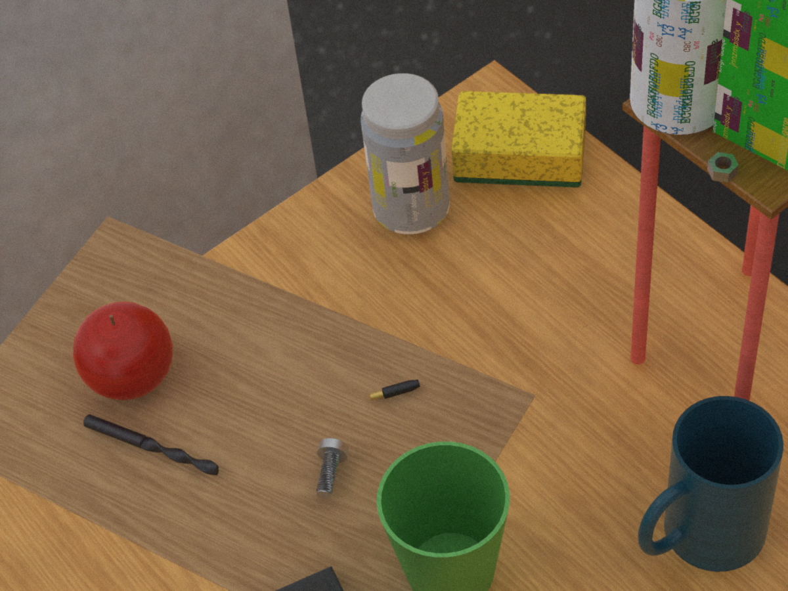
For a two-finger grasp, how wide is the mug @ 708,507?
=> 7 centimeters
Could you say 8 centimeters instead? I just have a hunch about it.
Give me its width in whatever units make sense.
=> 7 centimeters
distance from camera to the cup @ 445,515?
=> 122 centimeters
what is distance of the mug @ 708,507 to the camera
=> 114 centimeters
